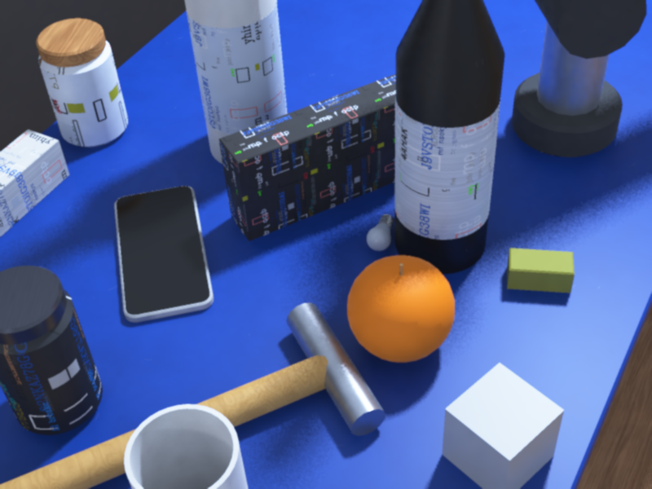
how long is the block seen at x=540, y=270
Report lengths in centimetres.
Approx. 5 centimetres

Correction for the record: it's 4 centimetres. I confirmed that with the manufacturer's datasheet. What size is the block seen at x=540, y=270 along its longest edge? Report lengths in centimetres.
4 centimetres

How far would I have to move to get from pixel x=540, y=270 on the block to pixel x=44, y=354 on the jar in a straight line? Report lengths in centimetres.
Approx. 29 centimetres

